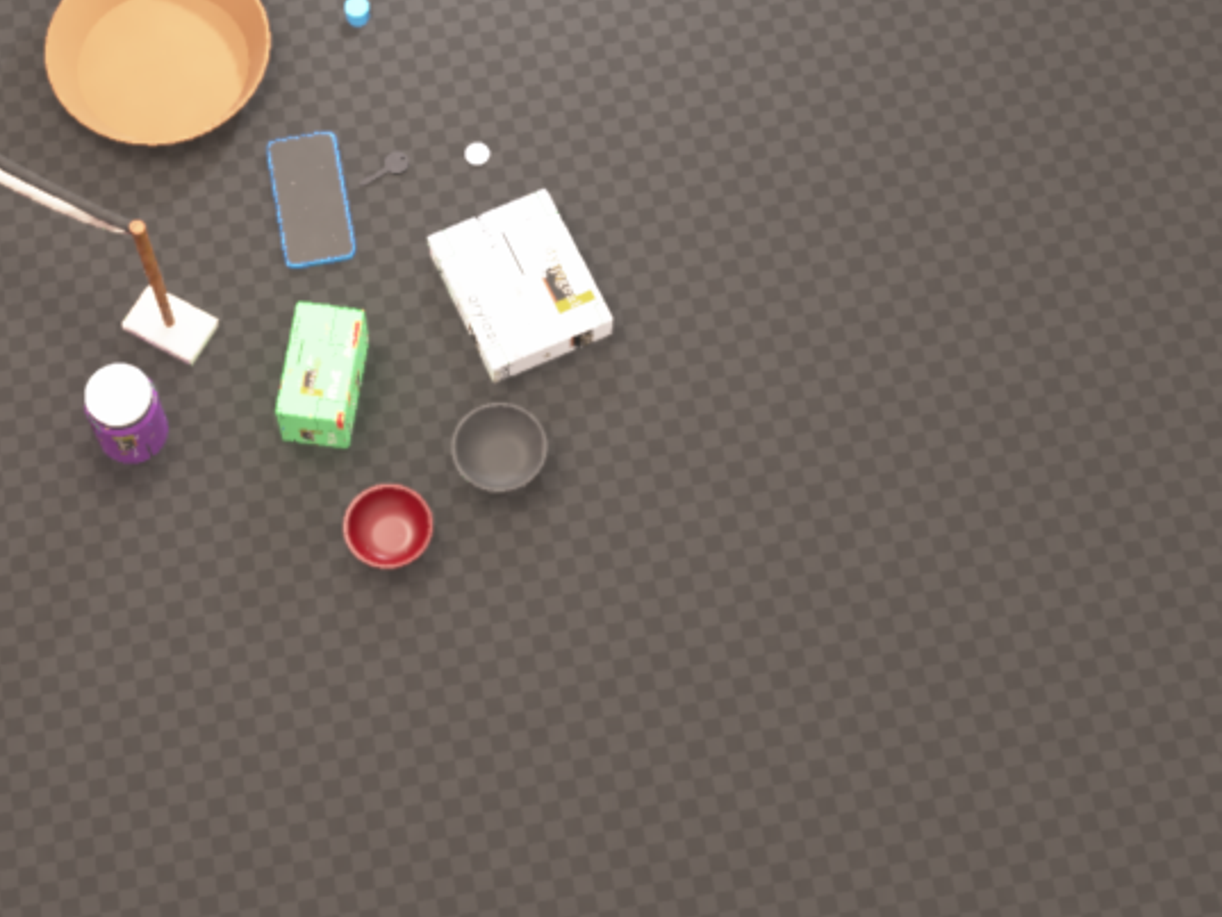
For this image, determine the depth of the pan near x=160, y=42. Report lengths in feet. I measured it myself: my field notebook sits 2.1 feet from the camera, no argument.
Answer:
8.8 feet or so.
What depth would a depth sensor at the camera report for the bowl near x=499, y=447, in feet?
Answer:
I'd estimate 8.2 feet.
